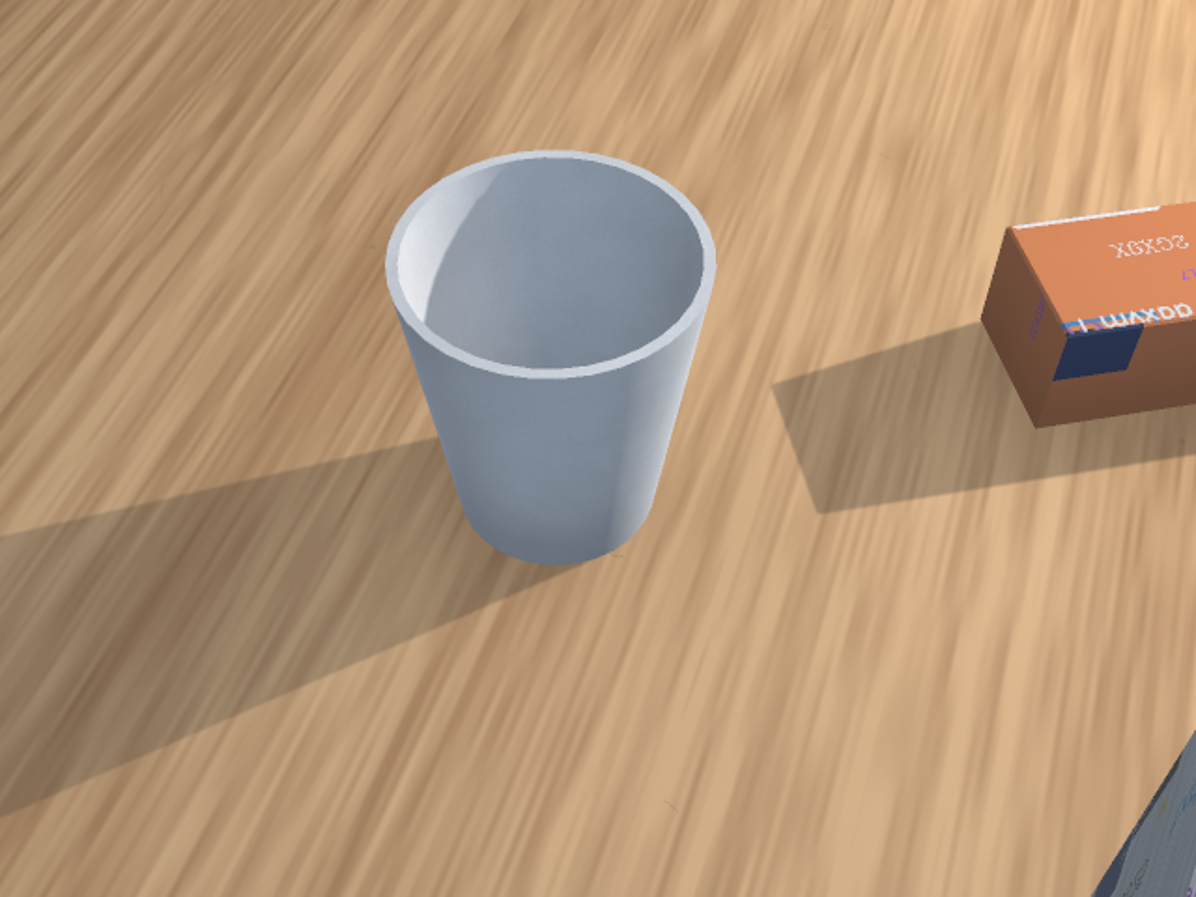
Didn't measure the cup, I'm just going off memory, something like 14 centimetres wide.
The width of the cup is 7 centimetres.
